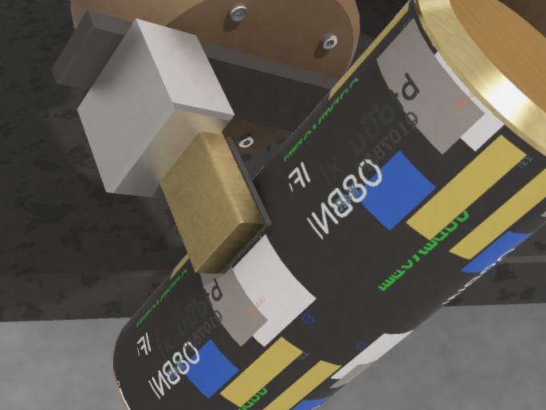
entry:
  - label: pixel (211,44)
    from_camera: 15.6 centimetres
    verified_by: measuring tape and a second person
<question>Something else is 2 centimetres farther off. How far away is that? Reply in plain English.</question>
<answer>It works out to 17.6 centimetres.</answer>
